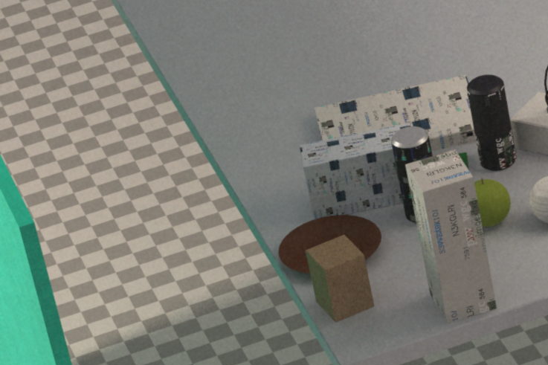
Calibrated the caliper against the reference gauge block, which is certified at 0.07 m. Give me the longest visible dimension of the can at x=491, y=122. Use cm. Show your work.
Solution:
Depth ≈ 481.4 cm
Edges: (483, 75), (499, 169)
Span in the image = √((499 − 483)² + (169 − 75)²) = 95 px
Focal length ≈ 3390 px
Real span = depth × span in the image ÷ focal length = 481.4 × 95 ÷ 3390 = 13.5 cm
